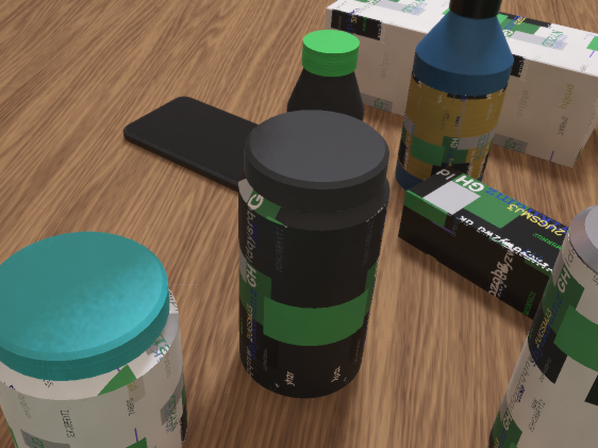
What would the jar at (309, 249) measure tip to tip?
~138 mm.
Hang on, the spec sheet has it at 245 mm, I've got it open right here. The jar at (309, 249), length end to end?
245 mm.
